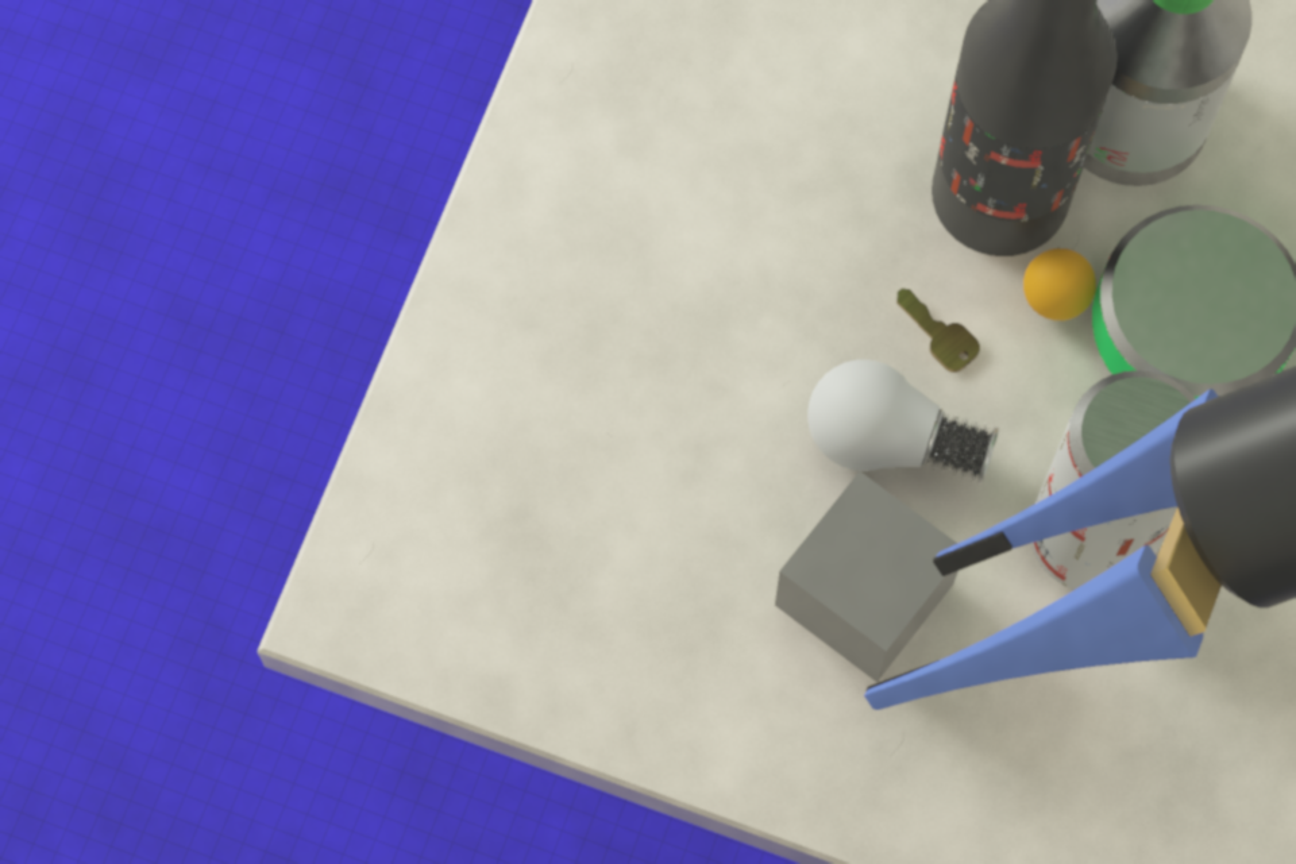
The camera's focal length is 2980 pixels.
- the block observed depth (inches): 46.4
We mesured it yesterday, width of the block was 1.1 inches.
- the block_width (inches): 1.1
